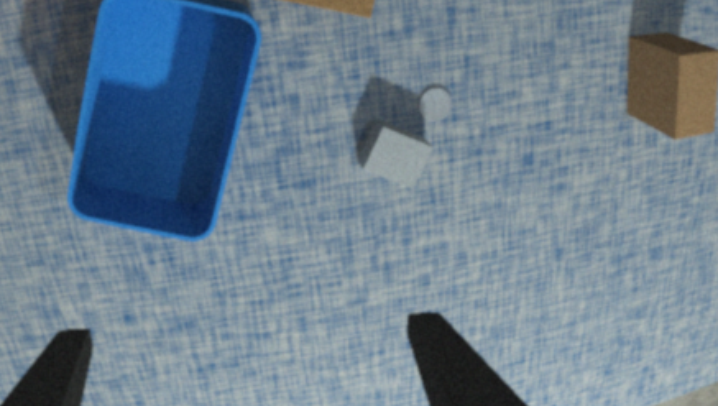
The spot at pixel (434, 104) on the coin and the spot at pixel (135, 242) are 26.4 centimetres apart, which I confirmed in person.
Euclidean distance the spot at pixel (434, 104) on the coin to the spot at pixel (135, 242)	26.4 centimetres
